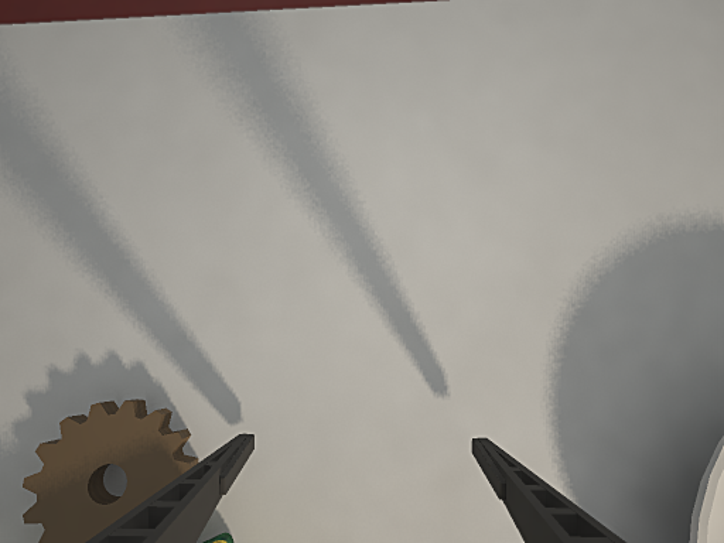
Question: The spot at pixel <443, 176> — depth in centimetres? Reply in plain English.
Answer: The camera sees the spot at pixel <443, 176> at a depth of 19.2 centimetres.

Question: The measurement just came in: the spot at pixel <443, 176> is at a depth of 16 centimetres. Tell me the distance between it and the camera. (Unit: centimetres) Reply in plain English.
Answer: The camera depth at the spot at pixel <443, 176> is 16 centimetres.

